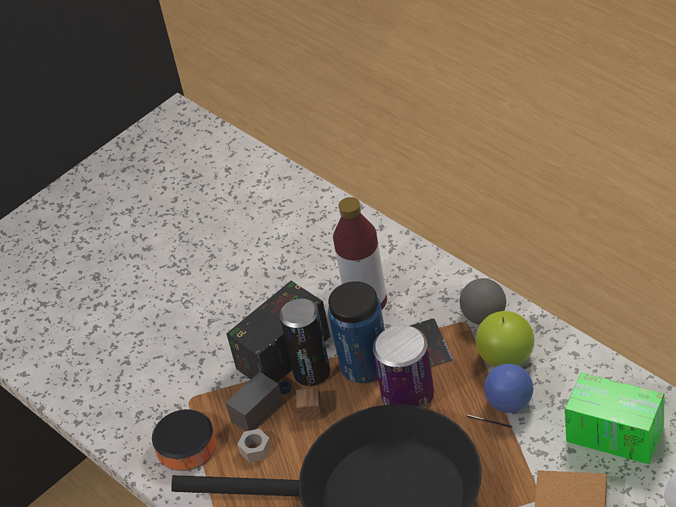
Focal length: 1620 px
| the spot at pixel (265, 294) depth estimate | 2.4 metres. |
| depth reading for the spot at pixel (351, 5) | 3.9 metres. |
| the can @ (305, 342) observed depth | 2.2 metres. |
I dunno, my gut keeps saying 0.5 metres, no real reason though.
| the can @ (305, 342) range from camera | 2.2 metres. |
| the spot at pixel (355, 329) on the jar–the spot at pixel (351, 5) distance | 1.9 metres. |
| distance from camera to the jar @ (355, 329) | 2.2 metres. |
